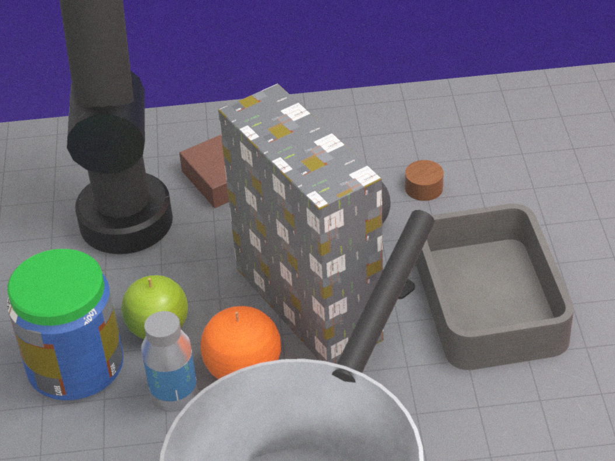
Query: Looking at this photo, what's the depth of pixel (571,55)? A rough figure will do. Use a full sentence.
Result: The distance from the camera to pixel (571,55) is 313 centimetres.
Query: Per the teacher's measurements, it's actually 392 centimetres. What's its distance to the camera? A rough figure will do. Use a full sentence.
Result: In camera coordinates, pixel (571,55) has a depth of 392 centimetres.
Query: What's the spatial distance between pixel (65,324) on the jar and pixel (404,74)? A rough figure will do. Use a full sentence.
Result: The direct distance between pixel (65,324) on the jar and pixel (404,74) works out to 255 centimetres.
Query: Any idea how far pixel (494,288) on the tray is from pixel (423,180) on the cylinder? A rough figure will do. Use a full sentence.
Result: The Euclidean distance from pixel (494,288) on the tray to pixel (423,180) on the cylinder measures 19 centimetres.
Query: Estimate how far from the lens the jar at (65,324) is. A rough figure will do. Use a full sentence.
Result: The depth at the jar at (65,324) is 146 centimetres.
